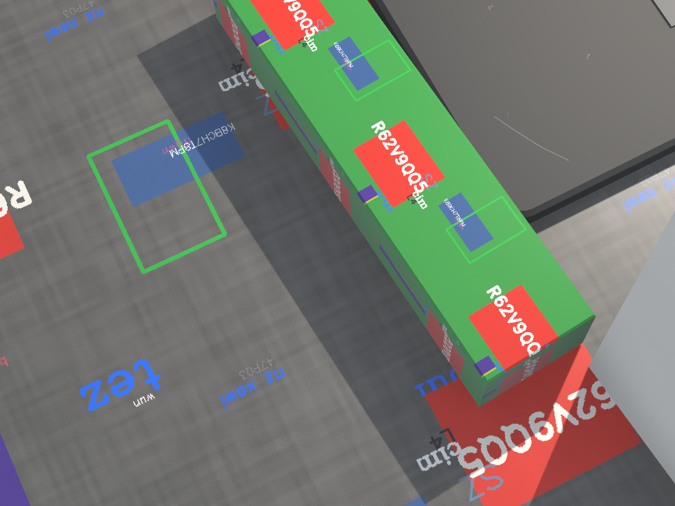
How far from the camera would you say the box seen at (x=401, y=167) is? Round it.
That's 50 centimeters.

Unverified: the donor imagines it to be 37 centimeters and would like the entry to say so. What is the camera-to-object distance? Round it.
The depth is 50 centimeters.

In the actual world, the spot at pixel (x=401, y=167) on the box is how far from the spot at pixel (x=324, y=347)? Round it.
approx 7 centimeters

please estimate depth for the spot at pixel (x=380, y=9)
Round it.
55 centimeters from the camera.

